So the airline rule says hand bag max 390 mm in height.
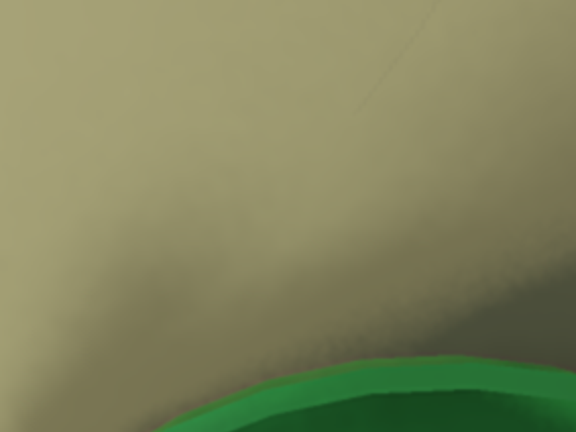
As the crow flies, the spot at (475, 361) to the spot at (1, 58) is 77 mm.
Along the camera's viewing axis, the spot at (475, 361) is 139 mm out.
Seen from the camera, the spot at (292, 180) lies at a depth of 175 mm.
